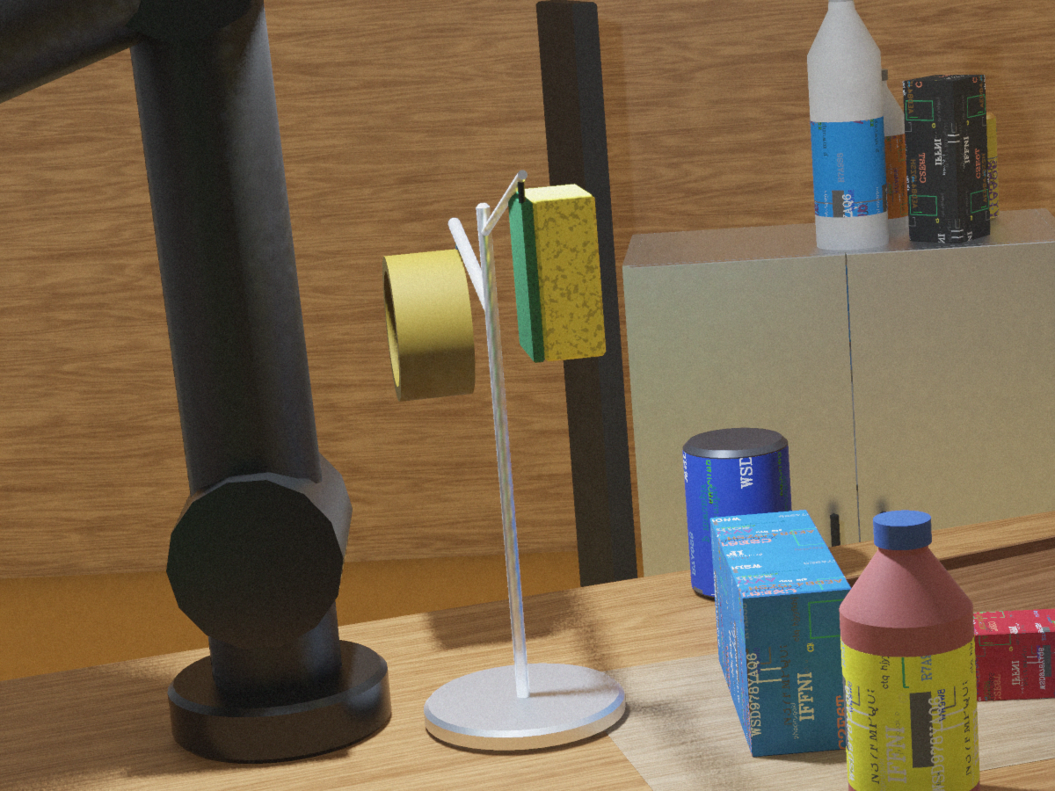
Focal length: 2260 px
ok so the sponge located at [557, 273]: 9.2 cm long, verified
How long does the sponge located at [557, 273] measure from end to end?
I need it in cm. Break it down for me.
Physical size = 9.2 cm (from the question)
No estimate is needed, so the answer is 9.2 cm.
